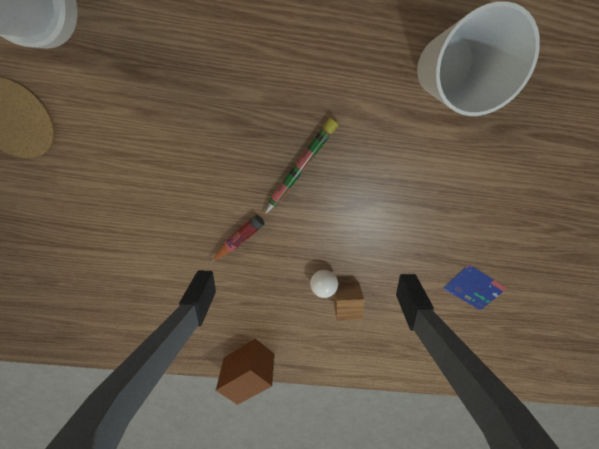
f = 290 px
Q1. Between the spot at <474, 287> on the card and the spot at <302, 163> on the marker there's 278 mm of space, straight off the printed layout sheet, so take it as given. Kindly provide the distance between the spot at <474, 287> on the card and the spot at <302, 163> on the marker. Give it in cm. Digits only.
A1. 27.8

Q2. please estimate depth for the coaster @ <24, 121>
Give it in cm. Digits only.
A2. 27.6

